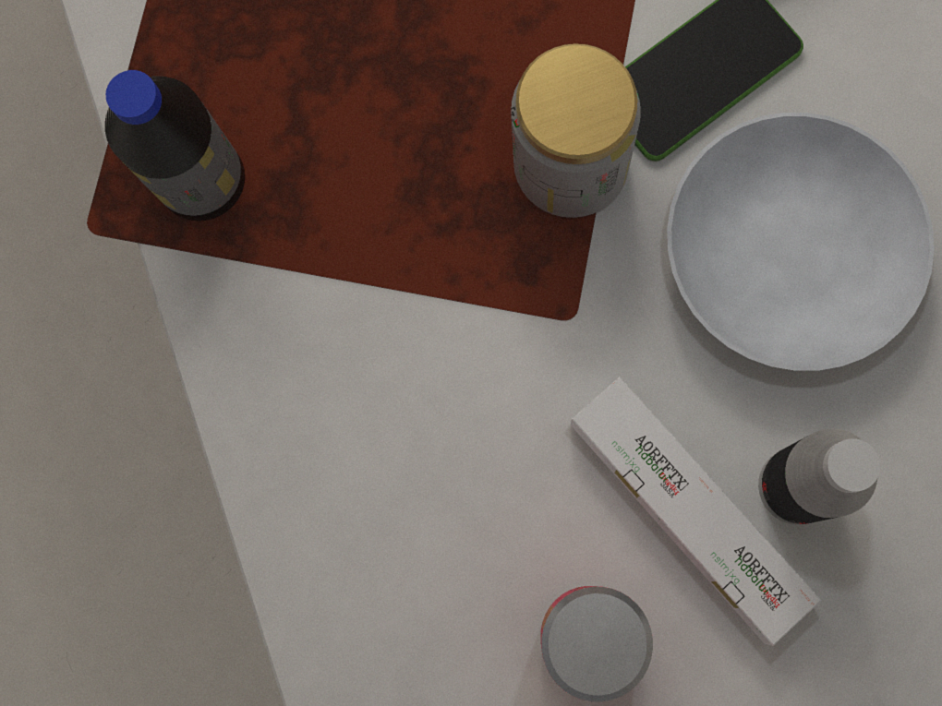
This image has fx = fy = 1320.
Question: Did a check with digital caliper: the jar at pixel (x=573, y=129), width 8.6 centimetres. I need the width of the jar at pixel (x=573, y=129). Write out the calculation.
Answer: Real size: about 8.6 cm (your figure)
Answer: 8.6 cm
